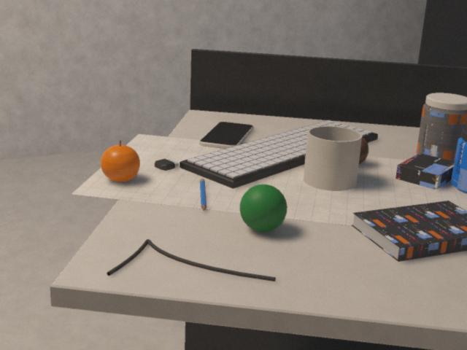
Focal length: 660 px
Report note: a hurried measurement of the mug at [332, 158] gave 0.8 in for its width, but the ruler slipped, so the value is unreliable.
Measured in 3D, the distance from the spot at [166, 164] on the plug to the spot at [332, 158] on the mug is 11.2 in.
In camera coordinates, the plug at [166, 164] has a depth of 44.9 in.
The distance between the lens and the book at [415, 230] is 35.8 in.
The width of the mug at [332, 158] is 3.4 in.
